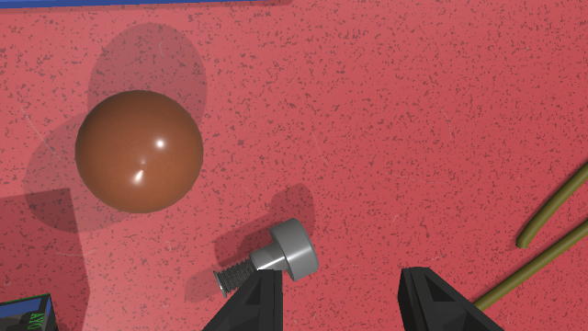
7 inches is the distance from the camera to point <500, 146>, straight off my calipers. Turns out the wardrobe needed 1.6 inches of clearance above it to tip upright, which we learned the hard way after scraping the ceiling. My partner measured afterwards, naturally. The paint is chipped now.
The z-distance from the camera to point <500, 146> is 7 inches.
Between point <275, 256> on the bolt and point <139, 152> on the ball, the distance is 2 inches.
